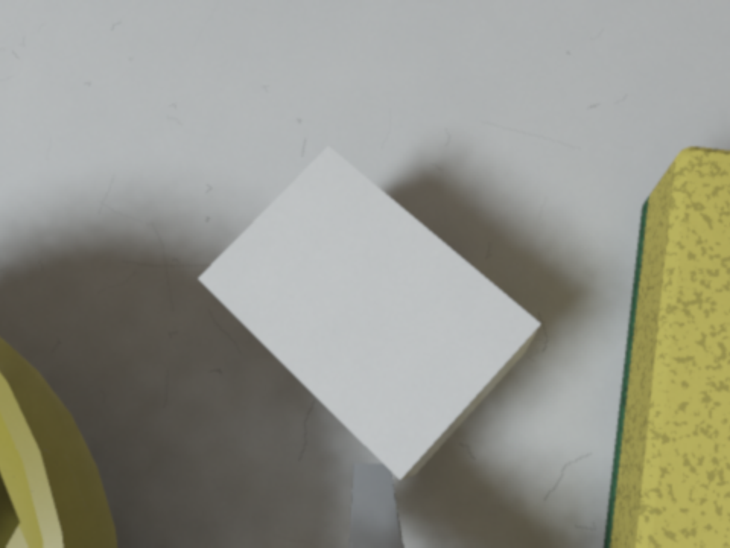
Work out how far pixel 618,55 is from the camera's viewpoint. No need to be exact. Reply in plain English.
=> 7 in or so.
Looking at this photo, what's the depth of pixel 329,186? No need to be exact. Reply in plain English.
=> Its depth is about 5 in.
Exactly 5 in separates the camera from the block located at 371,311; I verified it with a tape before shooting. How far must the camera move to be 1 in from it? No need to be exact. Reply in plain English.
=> Going by the figure you gave, it's 4 in.
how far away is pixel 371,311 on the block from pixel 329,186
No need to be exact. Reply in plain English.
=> I get 1 in.
